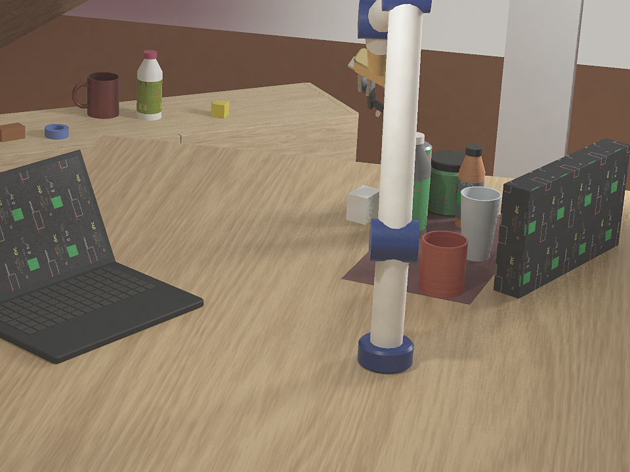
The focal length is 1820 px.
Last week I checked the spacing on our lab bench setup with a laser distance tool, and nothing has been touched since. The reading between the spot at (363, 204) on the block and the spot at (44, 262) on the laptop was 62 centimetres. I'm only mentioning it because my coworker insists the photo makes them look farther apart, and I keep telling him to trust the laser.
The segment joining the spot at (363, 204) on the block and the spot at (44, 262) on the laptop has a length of 62 centimetres.
